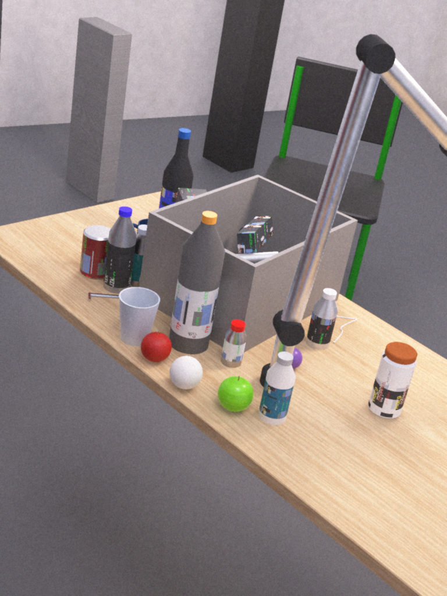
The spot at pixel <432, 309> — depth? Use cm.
approximately 379 centimeters
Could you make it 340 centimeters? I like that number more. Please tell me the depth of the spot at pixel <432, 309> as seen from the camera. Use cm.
approximately 379 centimeters
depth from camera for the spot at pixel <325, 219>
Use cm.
approximately 178 centimeters
